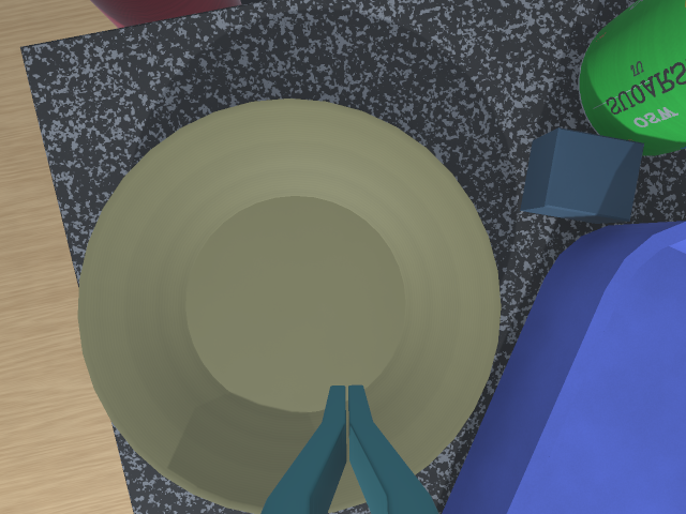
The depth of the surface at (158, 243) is 19.4 centimetres.
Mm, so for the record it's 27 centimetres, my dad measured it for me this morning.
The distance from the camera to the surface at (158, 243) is 27 centimetres.
